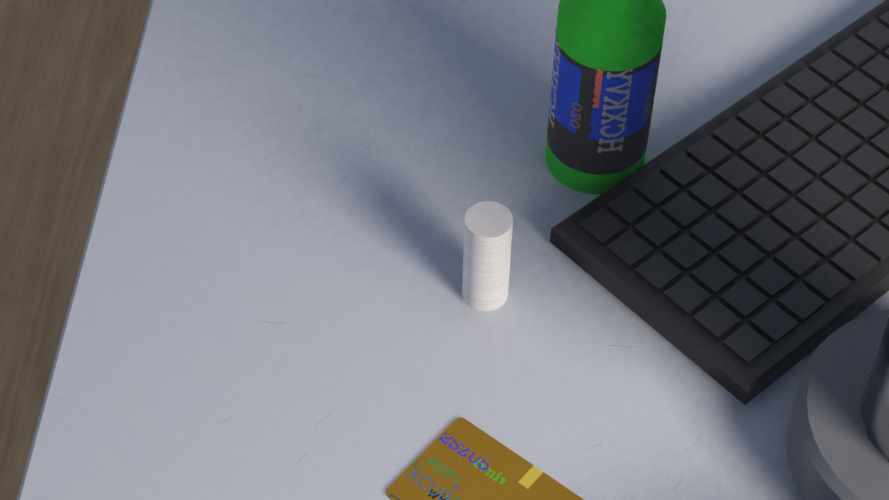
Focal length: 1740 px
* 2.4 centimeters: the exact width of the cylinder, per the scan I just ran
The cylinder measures 2.4 centimeters across.
